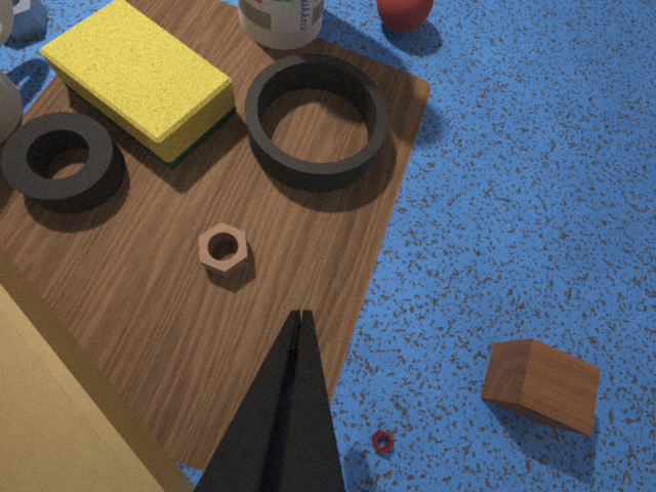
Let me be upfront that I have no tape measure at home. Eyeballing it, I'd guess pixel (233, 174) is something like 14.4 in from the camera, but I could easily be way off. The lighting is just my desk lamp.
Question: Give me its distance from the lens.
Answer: approx. 9.2 in

